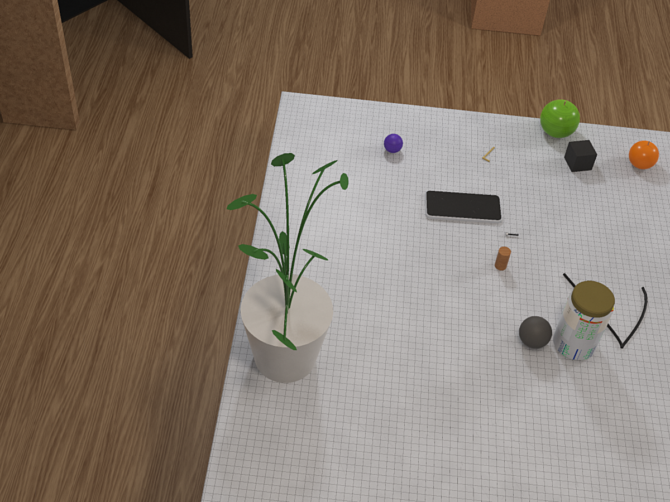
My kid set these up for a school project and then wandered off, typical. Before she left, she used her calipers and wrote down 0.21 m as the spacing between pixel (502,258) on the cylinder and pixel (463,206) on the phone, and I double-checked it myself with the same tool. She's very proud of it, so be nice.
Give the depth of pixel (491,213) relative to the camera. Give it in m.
That's 2.4 meters.
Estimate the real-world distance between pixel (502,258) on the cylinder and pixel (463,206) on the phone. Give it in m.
I'll go with the given 0.21 meters.
